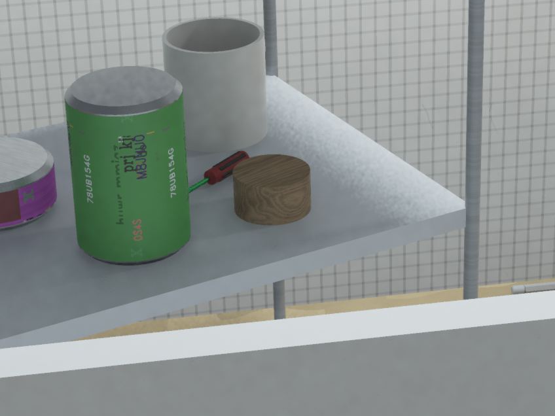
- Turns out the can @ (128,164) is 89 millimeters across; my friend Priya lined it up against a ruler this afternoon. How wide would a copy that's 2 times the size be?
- Going by the figure you gave, it's 178 millimeters.
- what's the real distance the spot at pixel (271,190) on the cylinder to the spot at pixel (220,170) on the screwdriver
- Straight line: 96 millimeters.
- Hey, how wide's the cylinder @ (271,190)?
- 62 millimeters
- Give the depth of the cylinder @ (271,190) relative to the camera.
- It's 1378 millimeters away.
